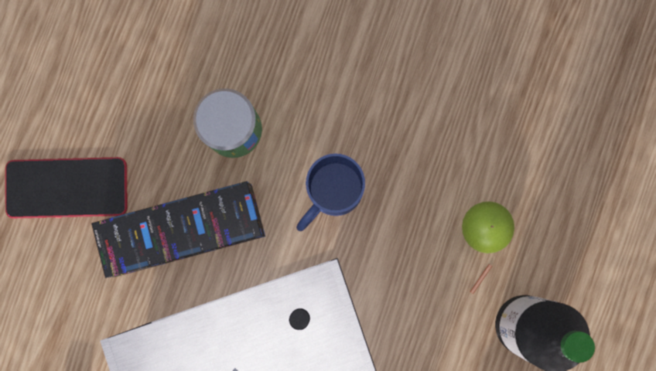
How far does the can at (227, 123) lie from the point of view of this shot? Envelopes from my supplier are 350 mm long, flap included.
About 1214 mm from the camera.
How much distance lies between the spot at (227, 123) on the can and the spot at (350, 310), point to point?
Around 292 mm.
